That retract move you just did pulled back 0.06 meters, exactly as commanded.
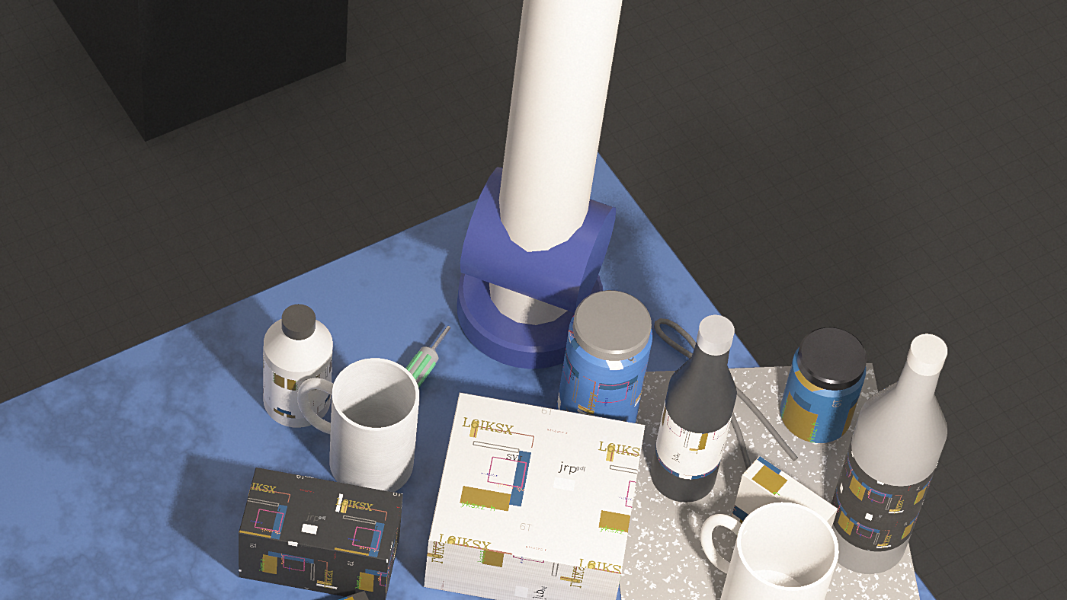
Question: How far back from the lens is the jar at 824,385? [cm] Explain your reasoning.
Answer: Actual size: about 6.5 cm
Endpoints: (789, 375), (859, 394)
Size in pixels = sqrt((859 - 789)^2 + (394 - 375)^2) = 73 px
Focal length: about 2830 px
Distance = focal length * actual size / size in pixels = 2830 * 6.5 / 73 = 252.0 cm
